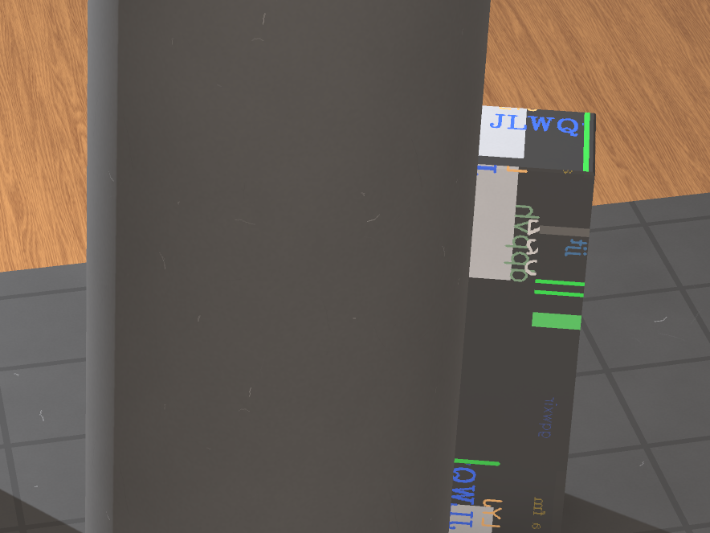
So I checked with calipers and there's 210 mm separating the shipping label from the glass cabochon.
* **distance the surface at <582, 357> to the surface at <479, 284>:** 178 mm.
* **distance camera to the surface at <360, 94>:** 387 mm.
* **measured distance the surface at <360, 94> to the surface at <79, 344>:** 630 mm.
